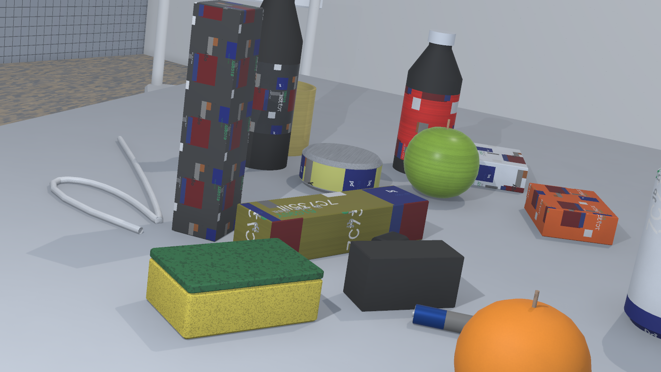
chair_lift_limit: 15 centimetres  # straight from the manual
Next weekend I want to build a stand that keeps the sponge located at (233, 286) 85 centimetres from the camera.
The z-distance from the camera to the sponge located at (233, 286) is 62 centimetres.
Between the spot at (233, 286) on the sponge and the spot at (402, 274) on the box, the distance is 14 centimetres.
